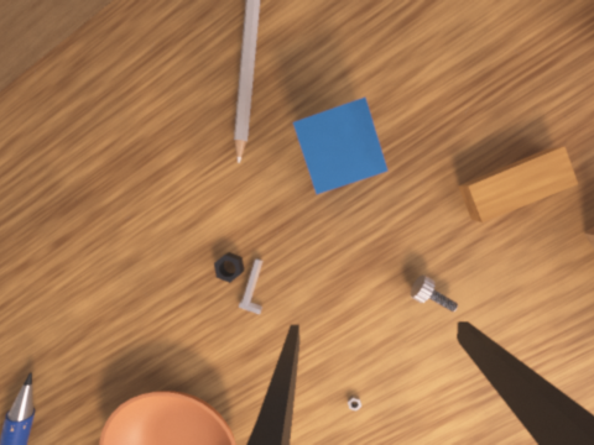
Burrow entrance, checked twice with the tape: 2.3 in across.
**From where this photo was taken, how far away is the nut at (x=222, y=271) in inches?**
Approx. 10 in.

